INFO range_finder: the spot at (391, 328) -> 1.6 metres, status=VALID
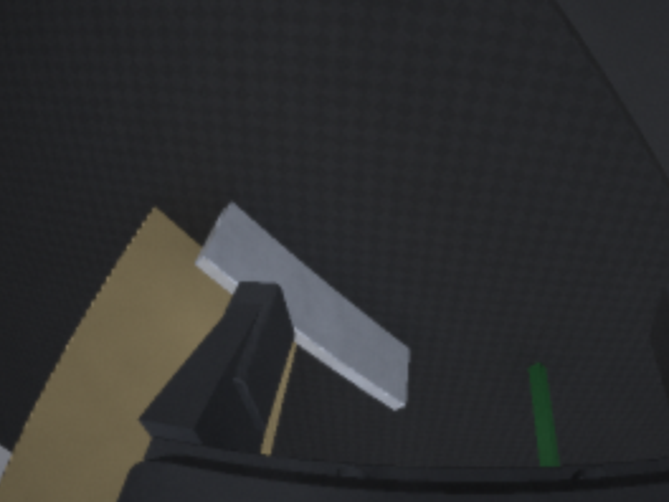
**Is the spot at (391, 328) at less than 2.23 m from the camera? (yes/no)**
Yes

